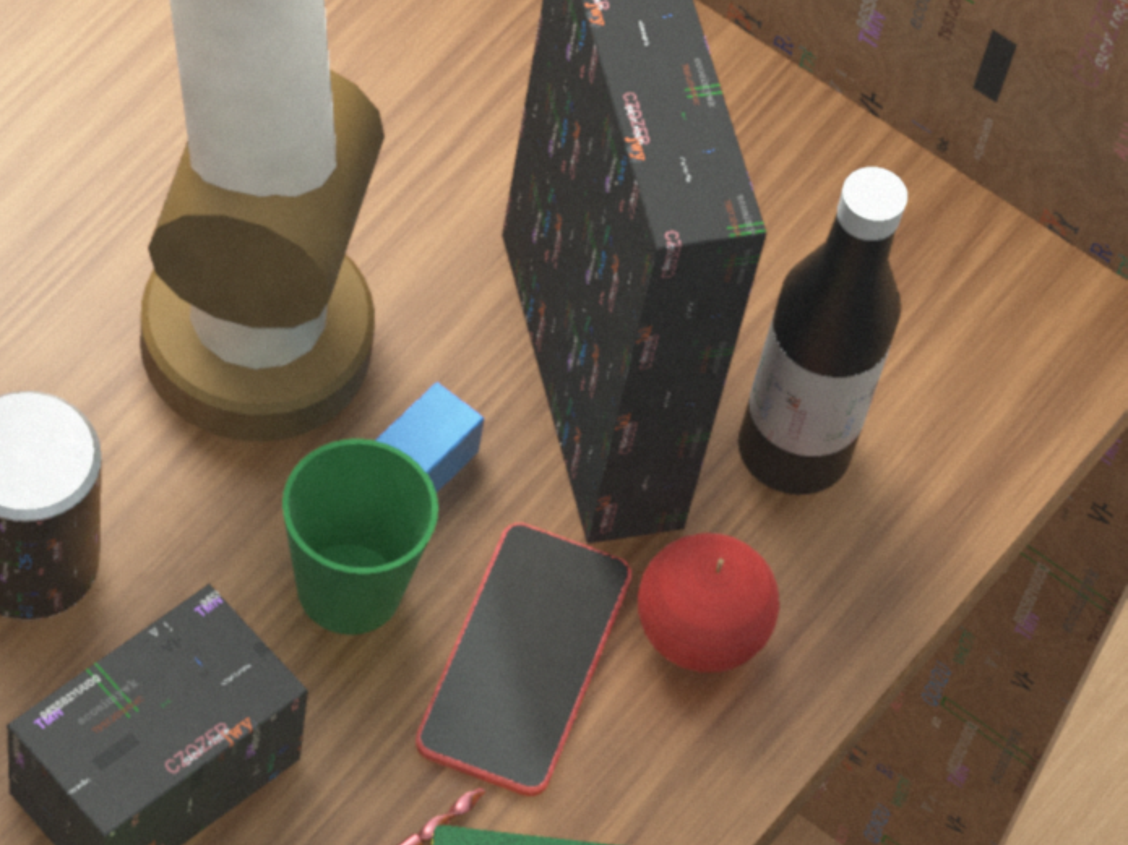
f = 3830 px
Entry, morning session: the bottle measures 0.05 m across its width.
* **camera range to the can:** 1.58 m.
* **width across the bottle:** 0.05 m.
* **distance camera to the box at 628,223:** 1.52 m.
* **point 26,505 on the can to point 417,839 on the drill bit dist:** 0.22 m.
